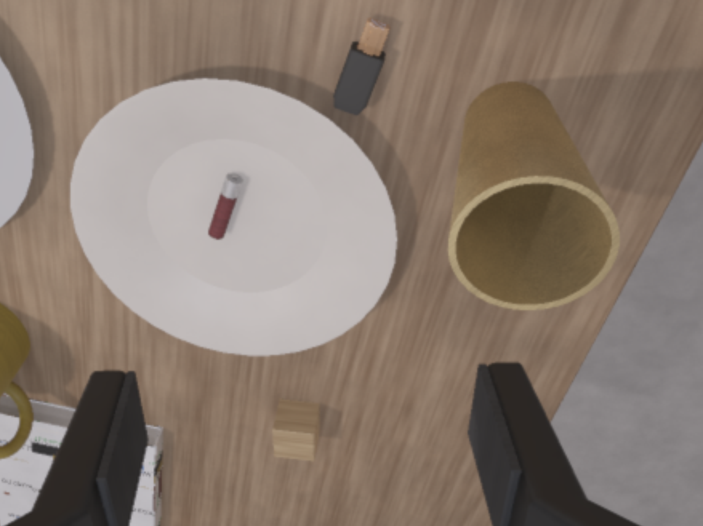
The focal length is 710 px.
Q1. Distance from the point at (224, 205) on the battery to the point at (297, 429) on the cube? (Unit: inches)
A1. 7.2 inches

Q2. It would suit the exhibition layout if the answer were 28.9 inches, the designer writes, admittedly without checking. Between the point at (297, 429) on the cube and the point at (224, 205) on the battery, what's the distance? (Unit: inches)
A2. 7.2 inches

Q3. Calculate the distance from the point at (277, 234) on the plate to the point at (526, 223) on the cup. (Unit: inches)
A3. 6.2 inches

